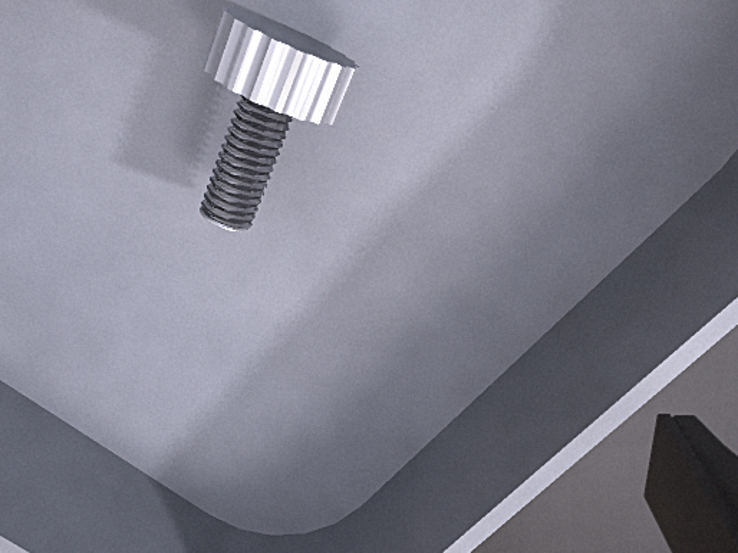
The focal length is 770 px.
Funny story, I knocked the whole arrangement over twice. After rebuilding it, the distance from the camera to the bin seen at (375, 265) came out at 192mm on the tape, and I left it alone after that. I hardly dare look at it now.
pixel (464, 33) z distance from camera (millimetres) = 171
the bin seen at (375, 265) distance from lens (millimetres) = 192
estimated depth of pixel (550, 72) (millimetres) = 174
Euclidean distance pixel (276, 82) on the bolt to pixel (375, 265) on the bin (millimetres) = 59
